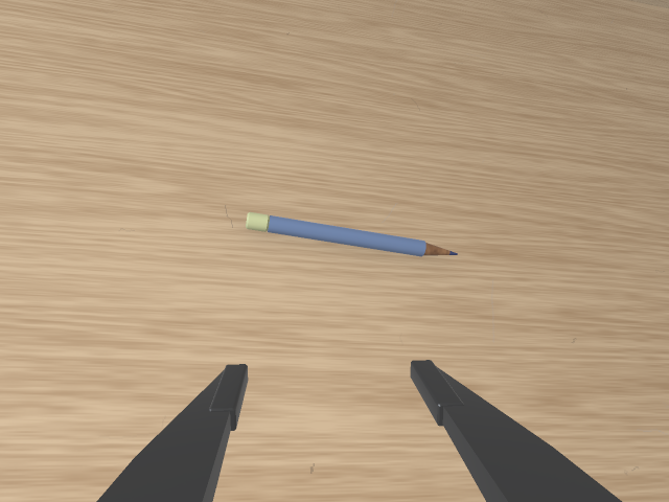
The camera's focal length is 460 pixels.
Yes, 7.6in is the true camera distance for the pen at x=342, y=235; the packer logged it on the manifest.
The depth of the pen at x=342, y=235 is 7.6in.
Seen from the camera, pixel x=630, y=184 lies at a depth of 11in.
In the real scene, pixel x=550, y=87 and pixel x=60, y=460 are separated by 13.7in, point to point.
